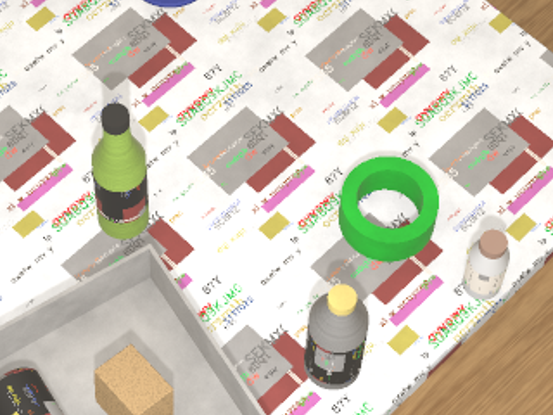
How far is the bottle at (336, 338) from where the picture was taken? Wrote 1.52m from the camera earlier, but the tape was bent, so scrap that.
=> 1.95m.
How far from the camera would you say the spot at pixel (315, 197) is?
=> 2.17m.
